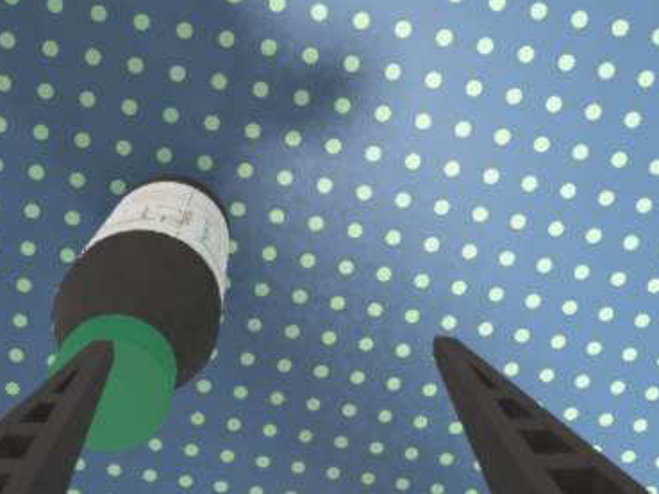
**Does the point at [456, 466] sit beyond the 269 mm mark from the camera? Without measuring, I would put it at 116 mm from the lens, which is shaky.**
yes

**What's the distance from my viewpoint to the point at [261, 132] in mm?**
Close to 277 mm.

